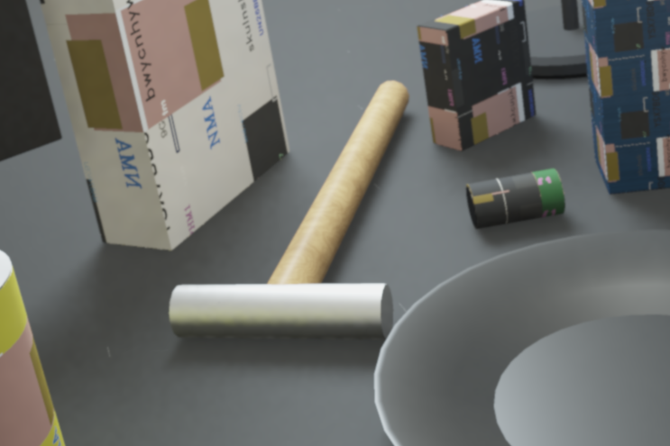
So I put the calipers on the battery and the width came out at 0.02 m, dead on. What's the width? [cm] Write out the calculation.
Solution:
Physical span = 2.0 cm (given)
No estimate is needed, so the answer is 2.0 cm.
